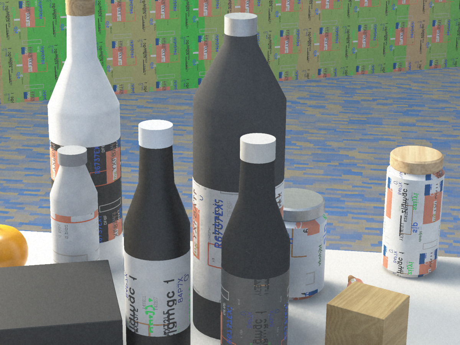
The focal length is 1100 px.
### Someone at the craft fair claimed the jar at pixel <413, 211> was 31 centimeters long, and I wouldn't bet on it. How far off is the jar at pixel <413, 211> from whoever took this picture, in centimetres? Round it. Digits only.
118

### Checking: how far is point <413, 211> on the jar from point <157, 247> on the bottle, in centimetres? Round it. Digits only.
34

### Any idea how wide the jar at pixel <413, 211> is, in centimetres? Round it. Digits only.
6

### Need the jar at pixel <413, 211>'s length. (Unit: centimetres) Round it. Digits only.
14

